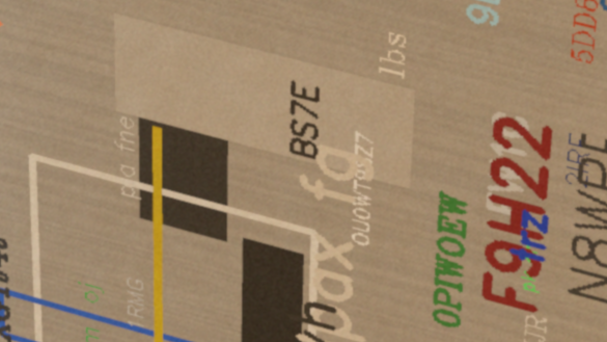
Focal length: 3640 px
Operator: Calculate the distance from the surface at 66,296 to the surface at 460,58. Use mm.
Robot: 96
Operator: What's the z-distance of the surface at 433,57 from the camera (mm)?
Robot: 547
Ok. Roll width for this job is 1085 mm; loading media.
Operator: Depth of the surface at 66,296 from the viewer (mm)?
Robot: 607
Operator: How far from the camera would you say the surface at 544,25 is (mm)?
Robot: 536
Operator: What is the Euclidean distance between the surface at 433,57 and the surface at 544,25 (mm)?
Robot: 20
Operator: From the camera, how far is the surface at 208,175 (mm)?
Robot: 579
